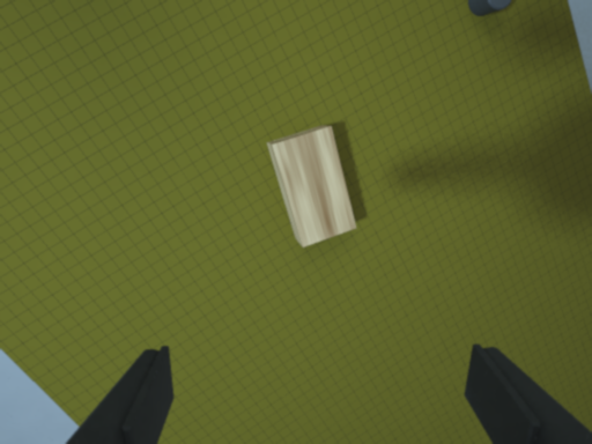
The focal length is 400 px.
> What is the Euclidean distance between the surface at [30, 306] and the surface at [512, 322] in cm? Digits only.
42.9
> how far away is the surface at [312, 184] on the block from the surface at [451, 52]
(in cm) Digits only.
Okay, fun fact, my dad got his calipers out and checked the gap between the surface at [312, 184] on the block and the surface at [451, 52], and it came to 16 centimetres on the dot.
16
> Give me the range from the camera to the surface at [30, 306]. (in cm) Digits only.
29.8
